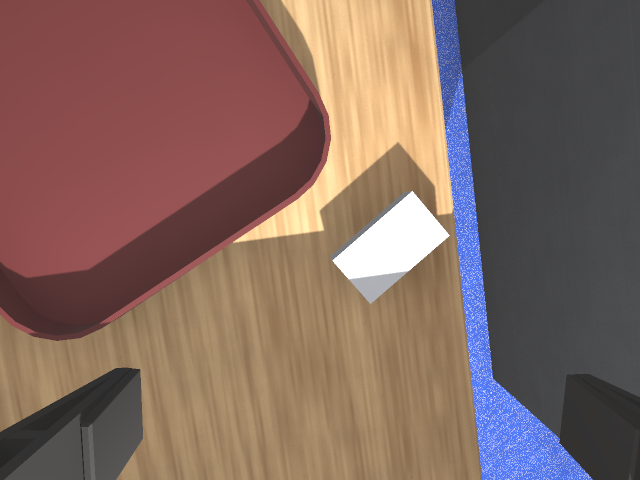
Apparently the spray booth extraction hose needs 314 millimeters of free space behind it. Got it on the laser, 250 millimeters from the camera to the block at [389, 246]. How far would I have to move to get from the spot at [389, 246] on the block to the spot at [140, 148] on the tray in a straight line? roughly 156 millimeters
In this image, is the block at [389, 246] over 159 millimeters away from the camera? yes
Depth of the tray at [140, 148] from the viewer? roughly 256 millimeters
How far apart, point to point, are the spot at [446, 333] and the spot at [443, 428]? roughly 62 millimeters
